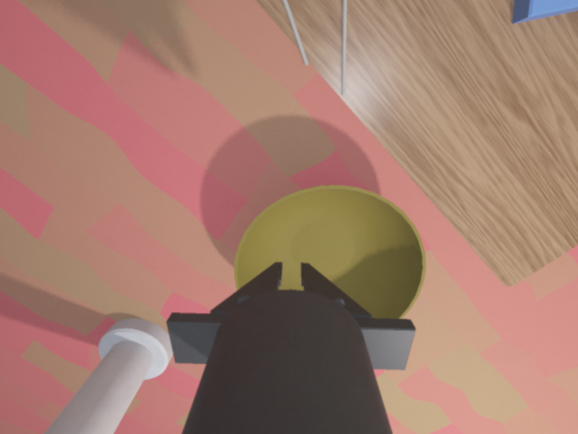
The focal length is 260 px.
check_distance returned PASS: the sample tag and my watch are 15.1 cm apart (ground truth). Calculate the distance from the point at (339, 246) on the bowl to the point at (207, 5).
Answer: 25.6 cm
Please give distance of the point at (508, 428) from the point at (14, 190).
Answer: 74.1 cm
